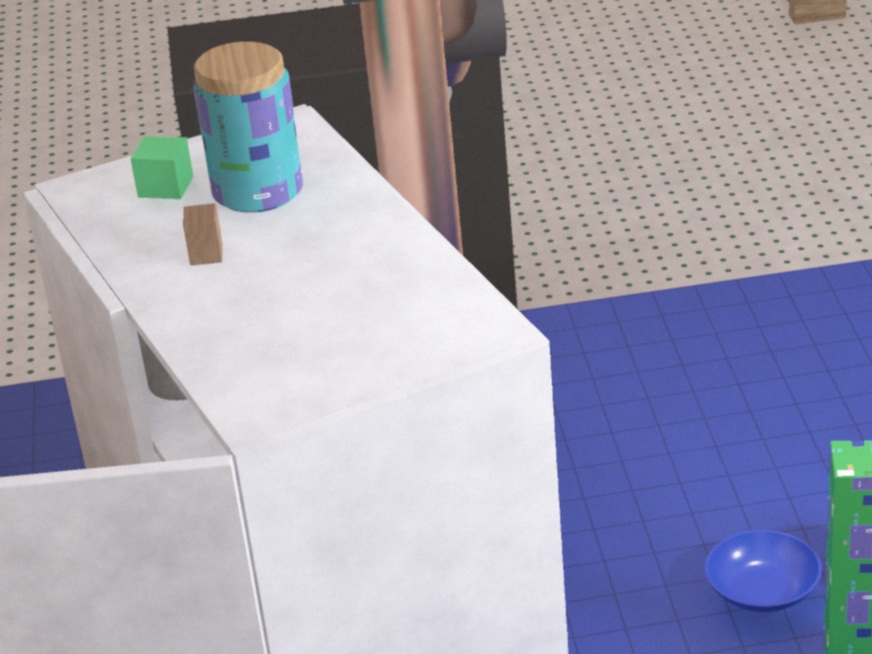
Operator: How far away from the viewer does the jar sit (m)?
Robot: 1.92 meters
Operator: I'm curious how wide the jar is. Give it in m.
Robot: 0.08 meters
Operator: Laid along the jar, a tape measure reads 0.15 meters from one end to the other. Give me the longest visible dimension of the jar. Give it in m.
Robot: 0.15 meters
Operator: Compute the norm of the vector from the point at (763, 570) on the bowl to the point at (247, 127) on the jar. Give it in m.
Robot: 0.7 meters
